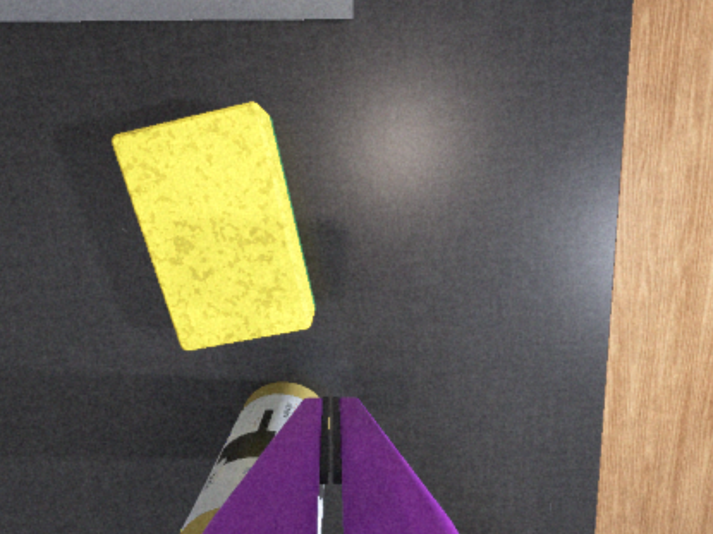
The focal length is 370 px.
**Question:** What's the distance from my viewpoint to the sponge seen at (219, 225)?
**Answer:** around 0.183m

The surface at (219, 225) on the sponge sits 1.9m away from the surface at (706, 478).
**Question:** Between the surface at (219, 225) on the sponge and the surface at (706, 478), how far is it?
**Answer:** 1.9m

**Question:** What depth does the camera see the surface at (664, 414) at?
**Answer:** around 1.277m

